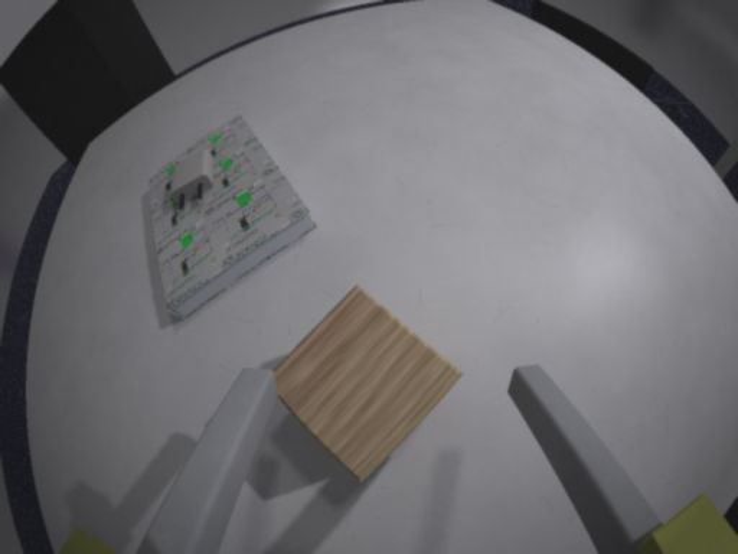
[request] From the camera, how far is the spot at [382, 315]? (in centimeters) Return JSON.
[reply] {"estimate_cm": 11.5}
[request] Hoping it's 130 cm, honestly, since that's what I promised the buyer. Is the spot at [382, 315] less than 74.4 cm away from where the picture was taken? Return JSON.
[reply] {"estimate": true}
